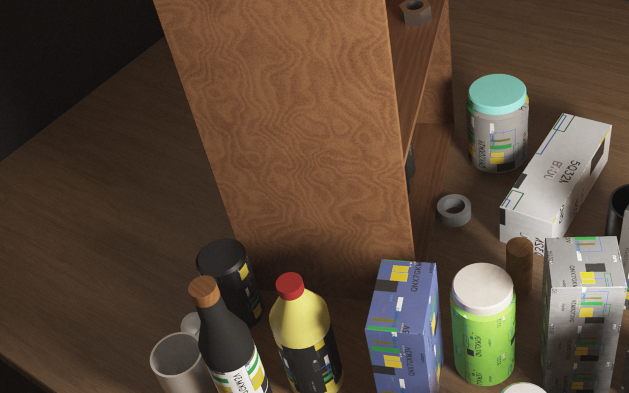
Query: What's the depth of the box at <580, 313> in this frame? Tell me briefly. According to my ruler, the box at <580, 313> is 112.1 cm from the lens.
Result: Depth: 112.1 cm.
